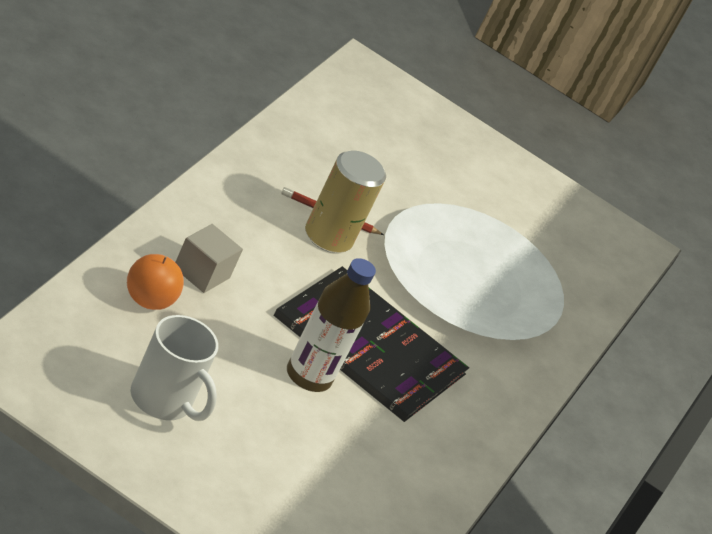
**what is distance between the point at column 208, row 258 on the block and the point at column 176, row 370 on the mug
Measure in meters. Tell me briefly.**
0.24m or so.

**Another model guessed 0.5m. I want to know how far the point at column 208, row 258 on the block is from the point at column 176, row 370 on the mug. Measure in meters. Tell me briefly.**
0.24m or so.

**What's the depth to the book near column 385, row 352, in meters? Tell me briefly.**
That's 2.6m.

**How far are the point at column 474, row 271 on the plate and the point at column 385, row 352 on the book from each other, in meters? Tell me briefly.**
Around 0.25m.

